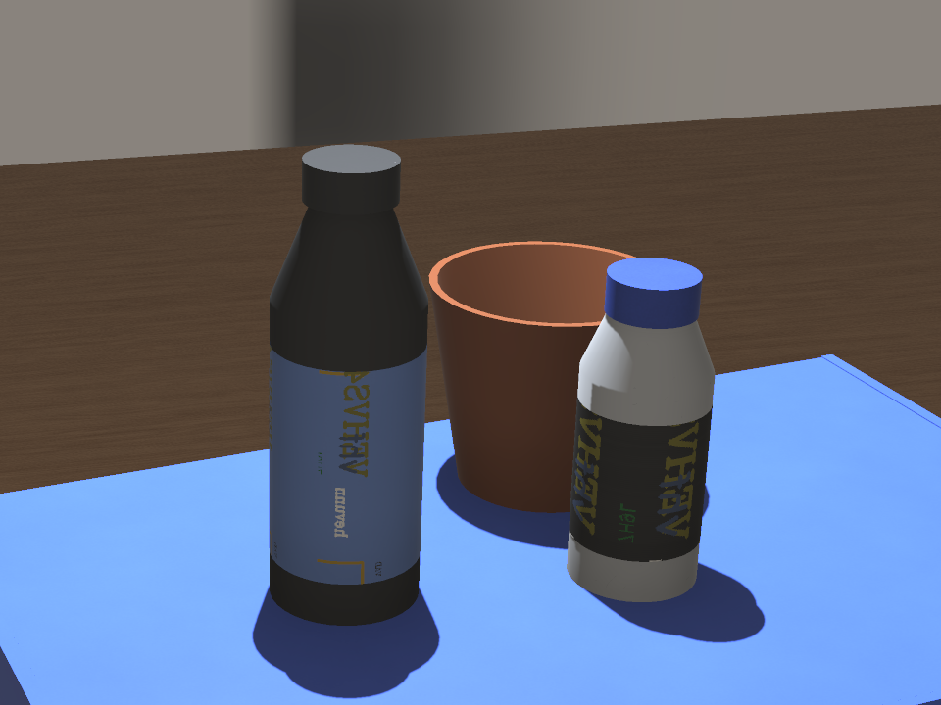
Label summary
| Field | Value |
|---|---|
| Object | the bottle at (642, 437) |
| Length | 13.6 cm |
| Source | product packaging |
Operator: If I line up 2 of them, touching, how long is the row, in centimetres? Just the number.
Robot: 27.2
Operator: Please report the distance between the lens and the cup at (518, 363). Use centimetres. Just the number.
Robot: 83.3
